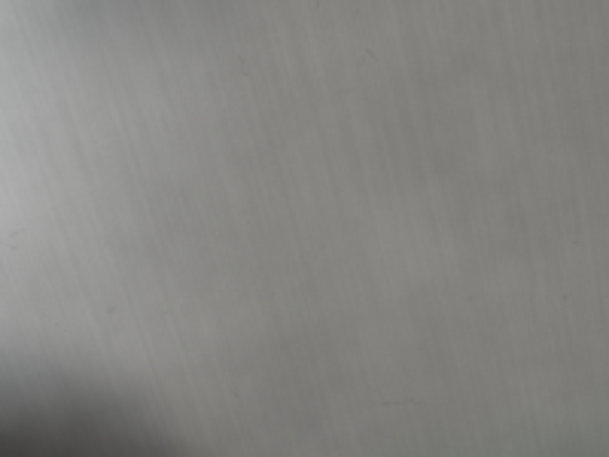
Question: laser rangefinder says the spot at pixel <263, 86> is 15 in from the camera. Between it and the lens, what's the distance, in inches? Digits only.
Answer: 15

